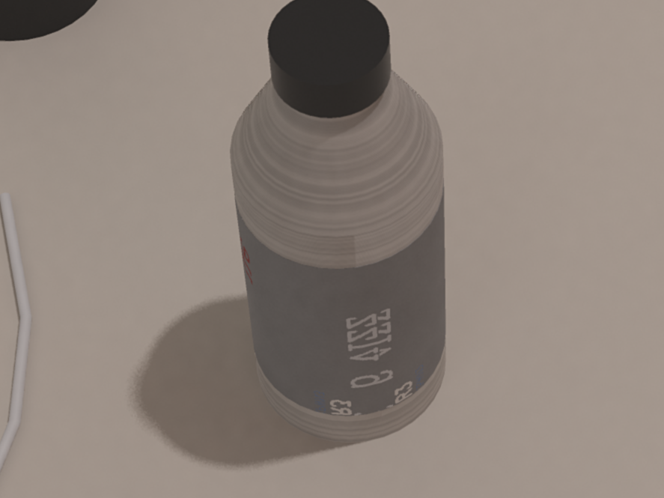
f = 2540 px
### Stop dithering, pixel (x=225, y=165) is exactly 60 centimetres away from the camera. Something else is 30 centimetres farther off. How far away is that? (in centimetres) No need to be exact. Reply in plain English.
Going by the figure you gave, it's 90 centimetres.

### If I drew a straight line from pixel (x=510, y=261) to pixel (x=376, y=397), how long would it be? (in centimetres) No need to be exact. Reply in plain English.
The straight-line distance between pixel (x=510, y=261) and pixel (x=376, y=397) is 6 centimetres.

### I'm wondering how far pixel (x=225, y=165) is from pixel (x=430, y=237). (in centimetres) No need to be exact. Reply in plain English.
A straight line from pixel (x=430, y=237) to pixel (x=225, y=165) would be 10 centimetres long.

